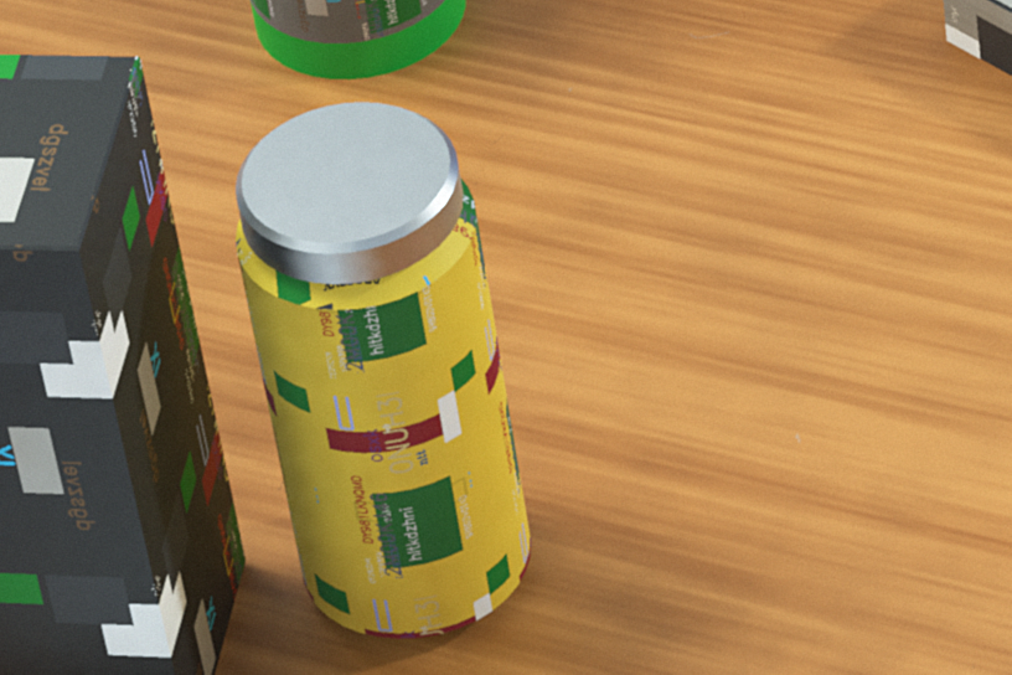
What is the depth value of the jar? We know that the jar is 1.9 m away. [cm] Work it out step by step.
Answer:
Distance = 190.0 cm (given)
Answer: 190.0 cm
